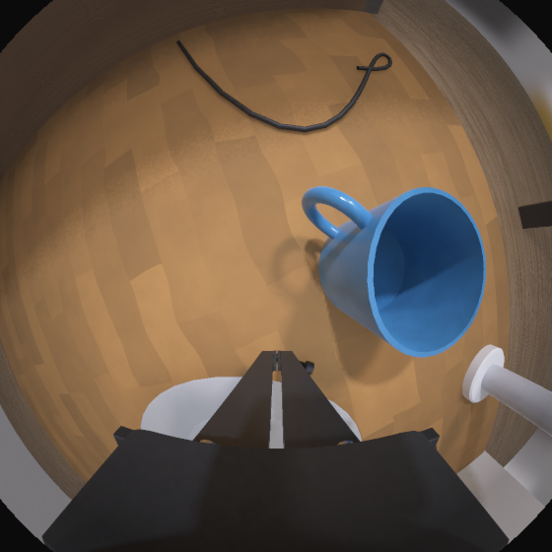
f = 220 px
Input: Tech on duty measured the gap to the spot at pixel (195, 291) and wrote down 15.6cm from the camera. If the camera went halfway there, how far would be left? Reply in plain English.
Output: It works out to 7.8cm.
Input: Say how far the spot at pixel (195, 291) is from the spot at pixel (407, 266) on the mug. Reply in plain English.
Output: As the crow flies, the spot at pixel (407, 266) on the mug to the spot at pixel (195, 291) is 16.4cm.
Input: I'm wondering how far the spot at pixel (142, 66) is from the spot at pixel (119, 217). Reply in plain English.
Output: From the spot at pixel (119, 217) to the spot at pixel (142, 66) it is 19.4cm.
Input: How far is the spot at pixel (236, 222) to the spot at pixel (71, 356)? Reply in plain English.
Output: The segment joining the spot at pixel (236, 222) and the spot at pixel (71, 356) has a length of 23.4cm.
